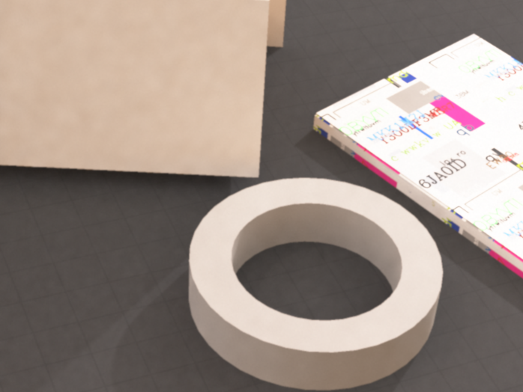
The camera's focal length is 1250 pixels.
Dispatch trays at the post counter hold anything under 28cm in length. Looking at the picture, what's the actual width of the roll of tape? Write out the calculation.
Distance ≈ 54.5 cm
Opposite edges: (189, 278), (440, 289)
Apparent size = √((440 − 189)² + (289 − 278)²) = 251 px
Physical size = distance × apparent size ÷ focal length = 54.5 × 251 ÷ 1250 = 10.9 cm
